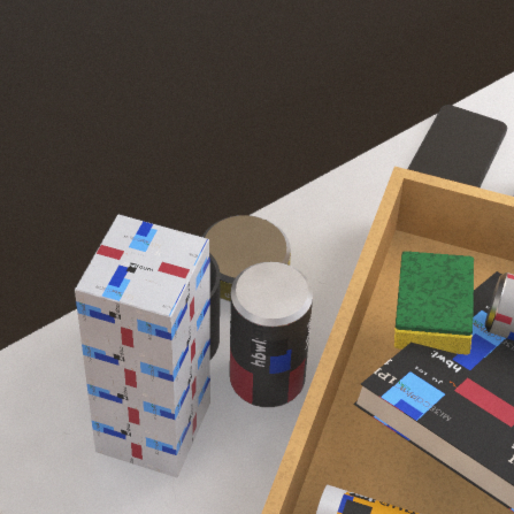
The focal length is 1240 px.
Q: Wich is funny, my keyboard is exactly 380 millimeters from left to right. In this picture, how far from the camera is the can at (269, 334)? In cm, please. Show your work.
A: Actual size ≈ 6.3 cm
Edges: (230, 335), (308, 335)
Apparent size = 308 - 230 = 78 px
Depth = focal length × actual size / apparent size = 1240 × 6.3 / 78 = 100.2 cm
